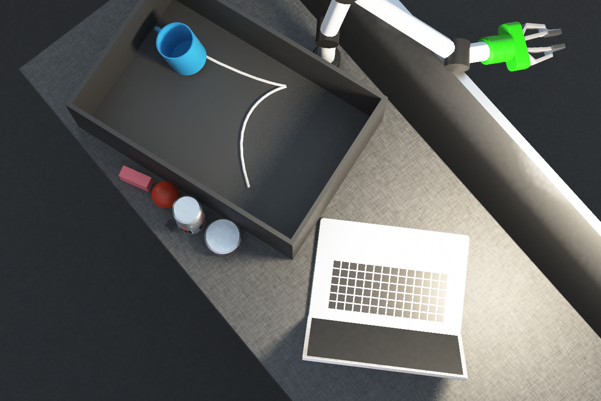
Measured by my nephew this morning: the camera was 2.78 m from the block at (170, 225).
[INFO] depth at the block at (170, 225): 2.78 m
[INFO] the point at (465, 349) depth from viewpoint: 2.73 m
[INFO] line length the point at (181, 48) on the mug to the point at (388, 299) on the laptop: 0.78 m
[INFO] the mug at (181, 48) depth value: 2.88 m
